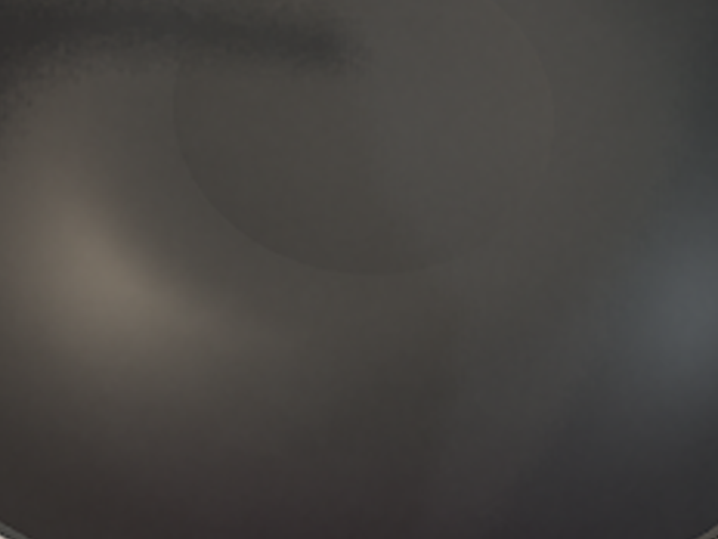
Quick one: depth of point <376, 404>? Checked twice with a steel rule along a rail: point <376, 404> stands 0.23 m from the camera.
0.23 m
